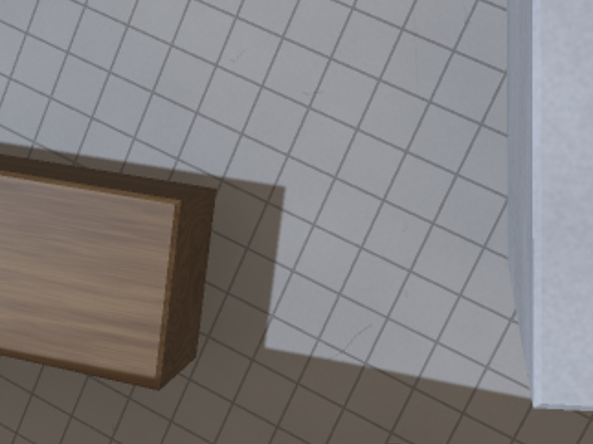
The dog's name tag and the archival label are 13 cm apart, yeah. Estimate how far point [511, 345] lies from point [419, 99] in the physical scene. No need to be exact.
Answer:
5 cm
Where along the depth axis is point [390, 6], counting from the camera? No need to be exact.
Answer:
18 cm
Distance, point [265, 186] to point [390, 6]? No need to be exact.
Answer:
5 cm
